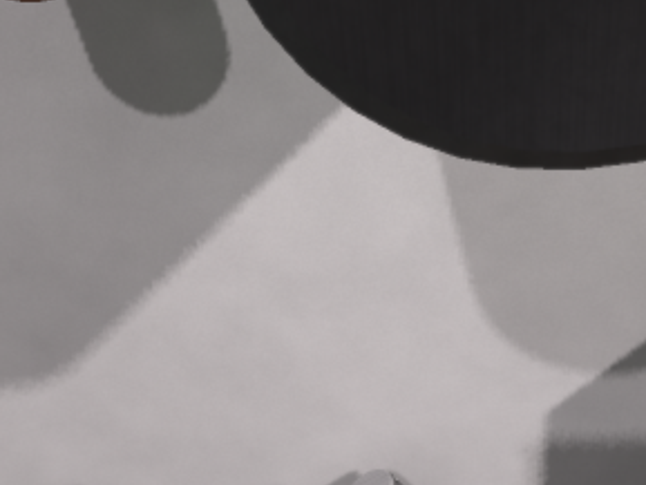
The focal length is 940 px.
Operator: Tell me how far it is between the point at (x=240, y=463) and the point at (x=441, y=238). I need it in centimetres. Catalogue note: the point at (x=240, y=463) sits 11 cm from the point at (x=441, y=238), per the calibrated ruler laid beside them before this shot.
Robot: 11 cm
